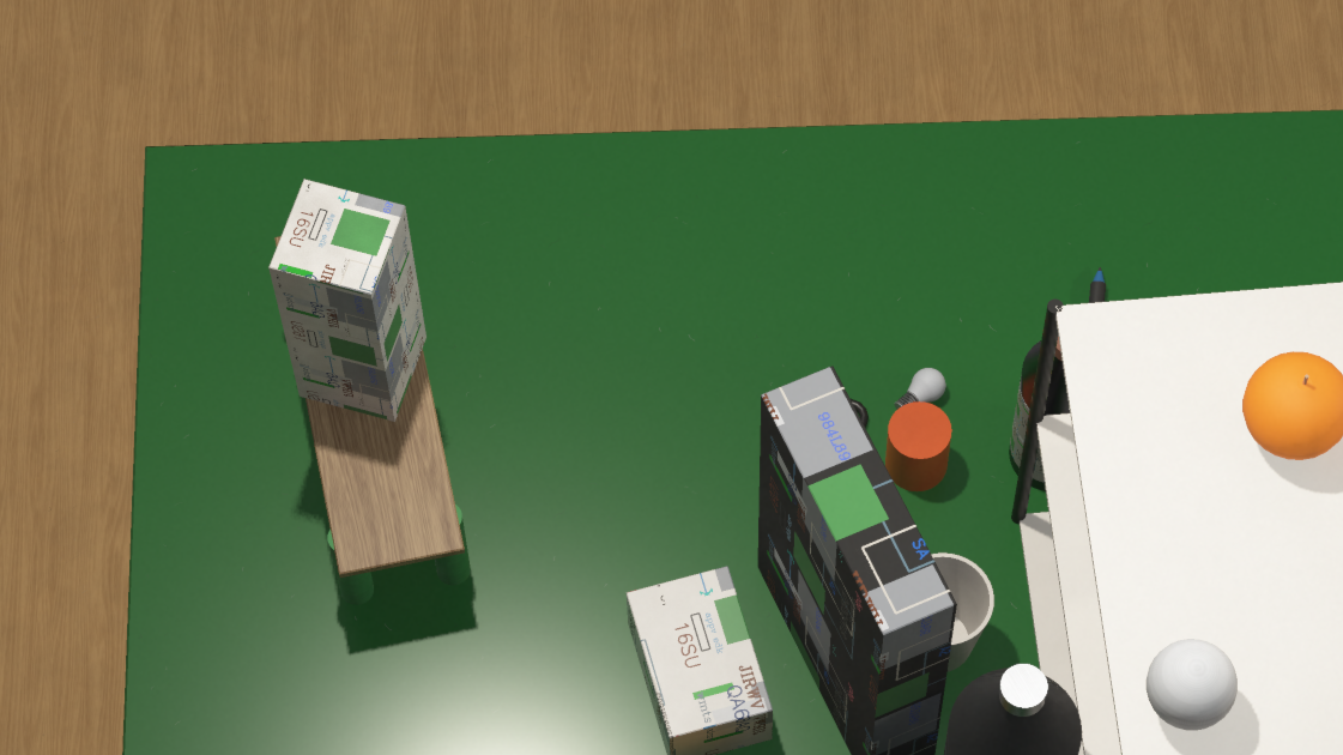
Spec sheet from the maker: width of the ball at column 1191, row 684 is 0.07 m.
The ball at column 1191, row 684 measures 0.07 m across.
